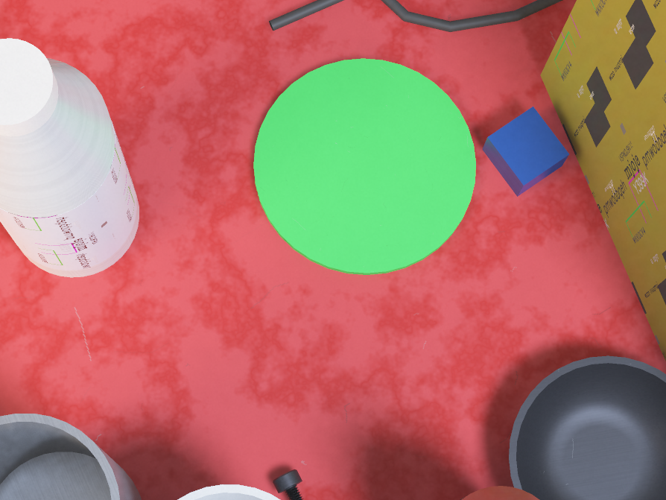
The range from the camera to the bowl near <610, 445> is 68.4 cm.
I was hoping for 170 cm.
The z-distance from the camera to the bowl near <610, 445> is 68.4 cm.
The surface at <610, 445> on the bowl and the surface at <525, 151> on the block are 13.1 cm apart.
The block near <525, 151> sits 69.6 cm from the camera.
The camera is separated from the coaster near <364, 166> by 70.8 cm.
